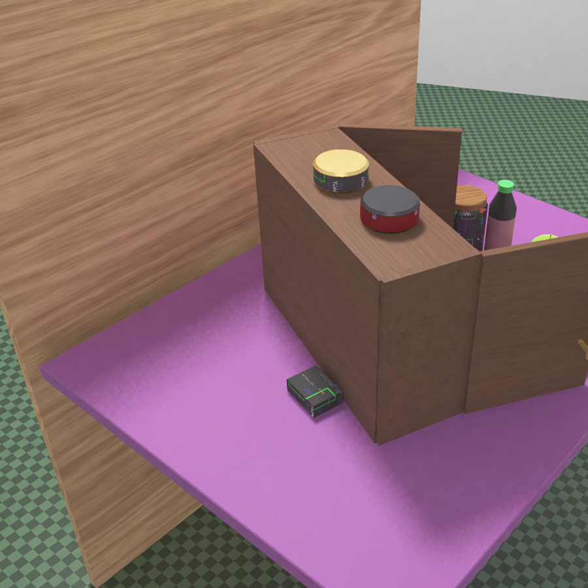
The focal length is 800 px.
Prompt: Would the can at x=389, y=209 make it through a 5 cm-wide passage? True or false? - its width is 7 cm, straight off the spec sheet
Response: false

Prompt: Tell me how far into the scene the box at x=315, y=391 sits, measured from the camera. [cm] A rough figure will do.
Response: ~107 cm

